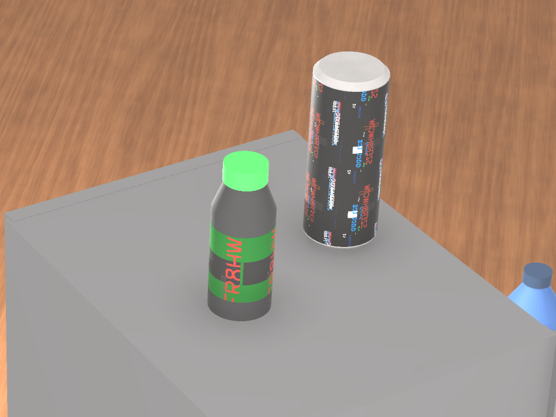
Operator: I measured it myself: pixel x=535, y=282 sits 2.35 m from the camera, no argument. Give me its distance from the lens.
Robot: 2.35 m
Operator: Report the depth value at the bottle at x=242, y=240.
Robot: About 1.51 m
